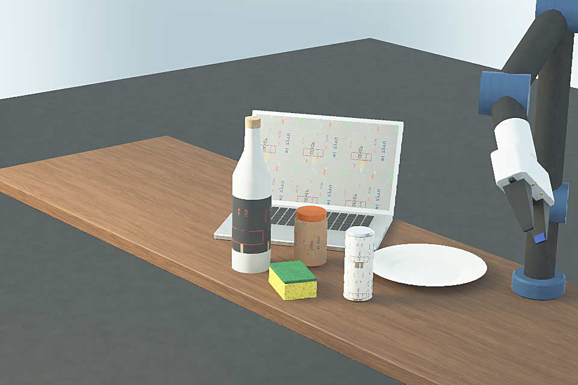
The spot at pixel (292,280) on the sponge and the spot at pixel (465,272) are 0.4 m apart.
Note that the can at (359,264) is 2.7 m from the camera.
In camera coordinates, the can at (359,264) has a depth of 2.7 m.
